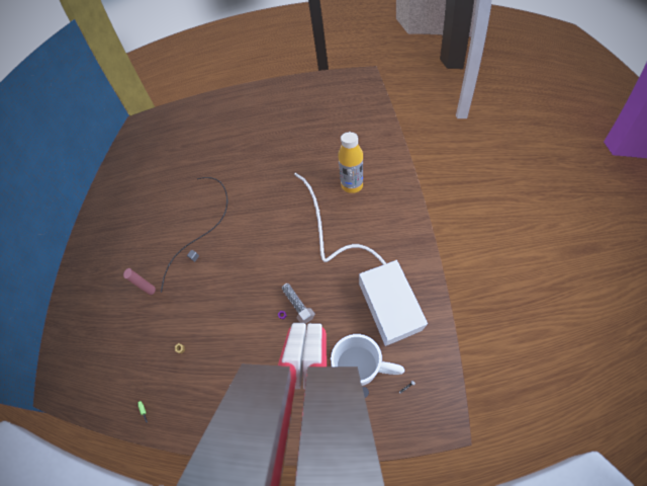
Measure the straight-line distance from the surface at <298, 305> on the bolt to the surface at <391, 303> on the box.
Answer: 6 inches
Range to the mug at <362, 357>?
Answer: 18 inches
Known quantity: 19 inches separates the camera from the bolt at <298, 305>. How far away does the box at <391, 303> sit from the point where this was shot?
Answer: 17.4 inches
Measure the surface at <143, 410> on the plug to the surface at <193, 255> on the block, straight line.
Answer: 12.4 inches
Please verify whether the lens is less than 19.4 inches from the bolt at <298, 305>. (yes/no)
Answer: Yes
